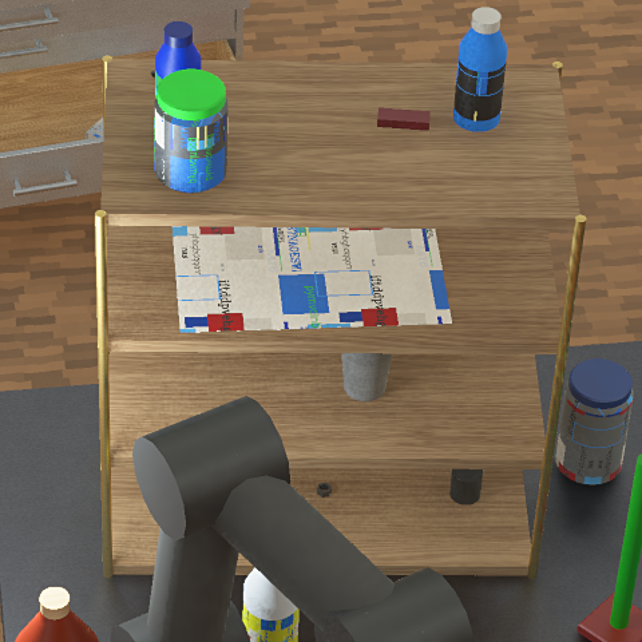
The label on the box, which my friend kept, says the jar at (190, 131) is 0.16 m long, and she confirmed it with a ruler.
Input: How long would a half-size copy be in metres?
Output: 0.08 m.
